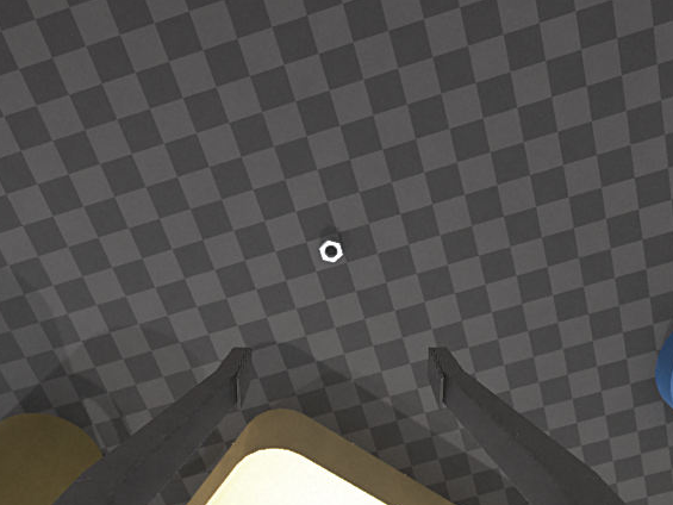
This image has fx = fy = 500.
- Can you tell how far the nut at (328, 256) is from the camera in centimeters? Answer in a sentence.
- The distance from the camera to the nut at (328, 256) is 31.7 centimetres.
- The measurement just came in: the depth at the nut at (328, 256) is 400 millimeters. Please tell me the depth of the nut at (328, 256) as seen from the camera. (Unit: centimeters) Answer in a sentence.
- The camera sees the nut at (328, 256) at a depth of 40 centimetres.
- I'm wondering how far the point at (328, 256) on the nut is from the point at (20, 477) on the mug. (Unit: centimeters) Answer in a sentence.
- The direct distance between the point at (20, 477) on the mug and the point at (328, 256) on the nut works out to 29 centimetres.
